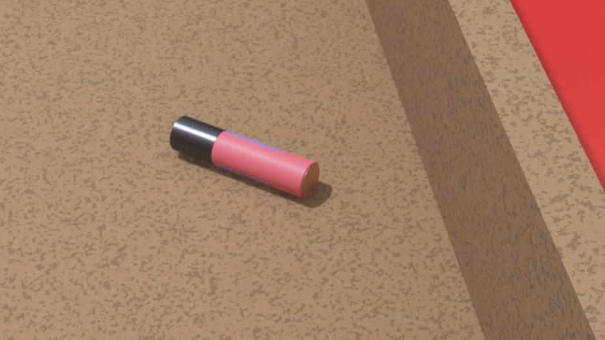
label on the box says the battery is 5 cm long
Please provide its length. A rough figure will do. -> 5 cm
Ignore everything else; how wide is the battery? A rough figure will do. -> 1 cm
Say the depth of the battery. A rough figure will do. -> 37 cm
